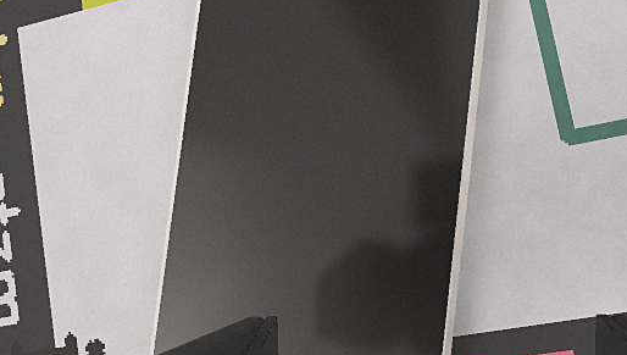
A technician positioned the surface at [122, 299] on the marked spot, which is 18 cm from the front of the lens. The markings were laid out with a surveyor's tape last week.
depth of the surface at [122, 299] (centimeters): 18
